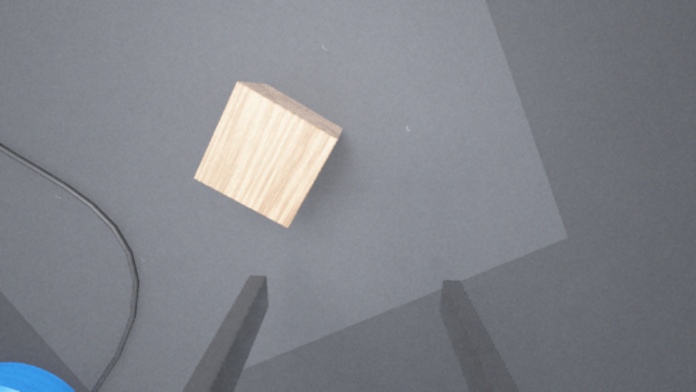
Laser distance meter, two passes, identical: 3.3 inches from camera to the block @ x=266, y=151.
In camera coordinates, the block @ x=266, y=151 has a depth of 3.3 inches.
